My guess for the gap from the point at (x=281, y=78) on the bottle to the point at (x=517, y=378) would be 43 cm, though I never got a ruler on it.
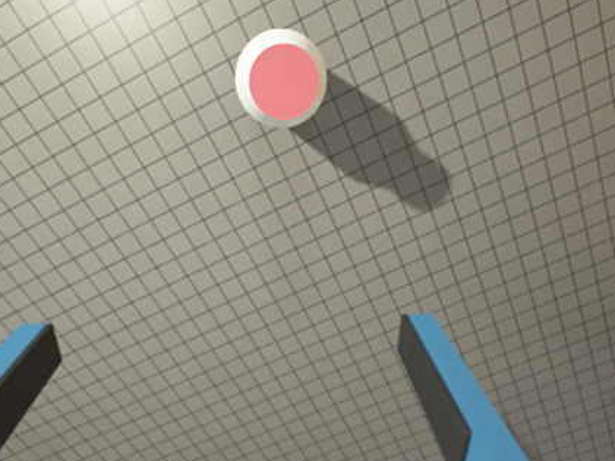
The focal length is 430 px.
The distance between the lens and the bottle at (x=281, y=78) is 18.6 cm.
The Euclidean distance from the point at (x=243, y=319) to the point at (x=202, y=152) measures 15.8 cm.
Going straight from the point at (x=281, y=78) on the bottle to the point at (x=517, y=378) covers 41 cm.
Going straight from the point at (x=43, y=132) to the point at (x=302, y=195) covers 20.9 cm.
